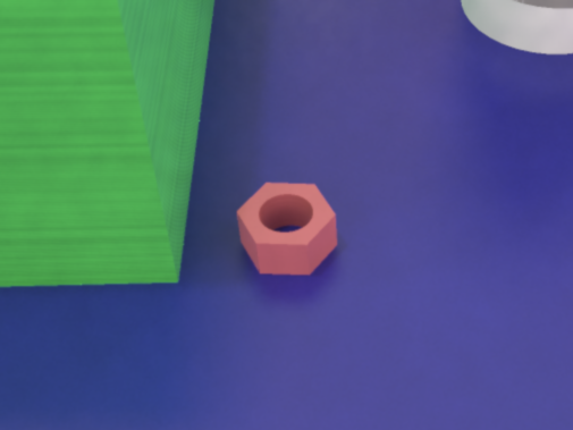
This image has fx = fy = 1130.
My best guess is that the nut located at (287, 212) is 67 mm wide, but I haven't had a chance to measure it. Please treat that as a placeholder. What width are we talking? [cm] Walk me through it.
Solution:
Depth: about 25.3 cm
Opposite edges: (239, 228), (335, 228)
Size in the image = 335 - 239 = 96 px
Real size = depth * size in the image / focal length = 25.3 * 96 / 1130 = 2.1 cm
